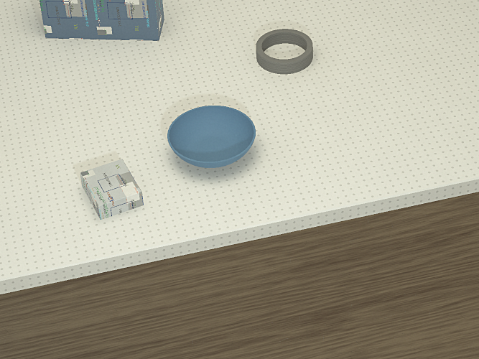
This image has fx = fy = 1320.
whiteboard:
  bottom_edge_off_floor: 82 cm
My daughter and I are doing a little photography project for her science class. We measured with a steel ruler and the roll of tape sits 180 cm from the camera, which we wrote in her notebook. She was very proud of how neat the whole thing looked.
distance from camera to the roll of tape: 180 cm
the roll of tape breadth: 8 cm
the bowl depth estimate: 172 cm
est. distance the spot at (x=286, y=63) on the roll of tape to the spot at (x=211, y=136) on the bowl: 17 cm
